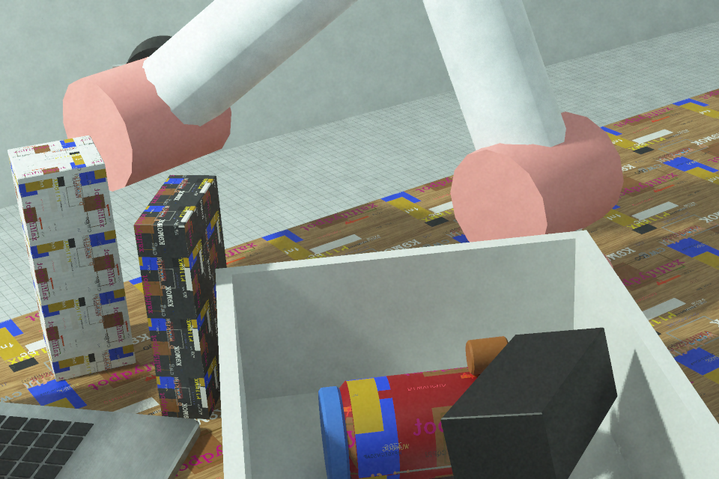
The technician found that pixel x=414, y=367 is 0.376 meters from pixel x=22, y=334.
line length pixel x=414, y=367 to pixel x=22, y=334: 0.376 meters.
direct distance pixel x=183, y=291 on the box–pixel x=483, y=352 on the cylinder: 0.238 meters.
